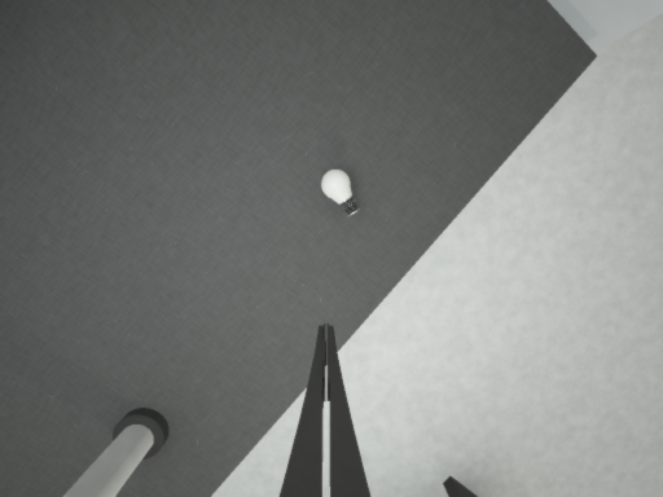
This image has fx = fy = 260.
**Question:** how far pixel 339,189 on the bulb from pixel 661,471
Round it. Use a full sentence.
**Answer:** The vector from pixel 339,189 on the bulb to pixel 661,471 has a length of 262 centimetres.

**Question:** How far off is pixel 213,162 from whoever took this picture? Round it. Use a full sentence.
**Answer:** Pixel 213,162 is at a depth of 43 centimetres.

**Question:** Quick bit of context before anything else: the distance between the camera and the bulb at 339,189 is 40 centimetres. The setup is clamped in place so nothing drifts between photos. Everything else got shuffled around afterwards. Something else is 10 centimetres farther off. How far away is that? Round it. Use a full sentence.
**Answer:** That would be 50 centimetres.

